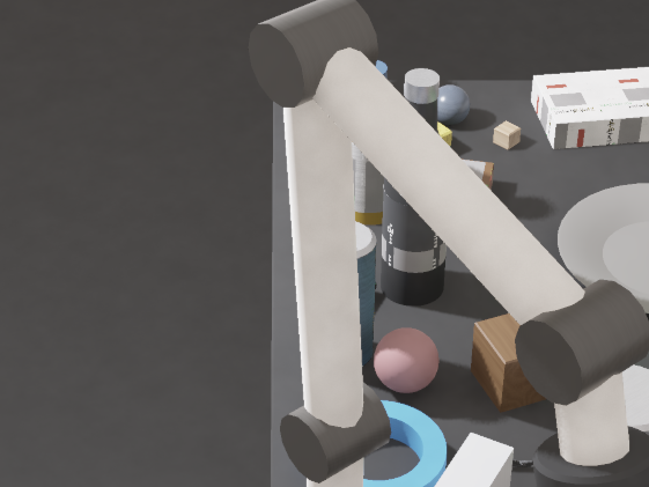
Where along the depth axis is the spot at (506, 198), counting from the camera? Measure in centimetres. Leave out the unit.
171.5

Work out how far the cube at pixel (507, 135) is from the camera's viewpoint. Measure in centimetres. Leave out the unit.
177.3

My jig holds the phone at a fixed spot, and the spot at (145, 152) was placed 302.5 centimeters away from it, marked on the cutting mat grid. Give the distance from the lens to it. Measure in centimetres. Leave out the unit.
302.5

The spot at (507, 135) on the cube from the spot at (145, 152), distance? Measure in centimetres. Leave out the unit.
135.2

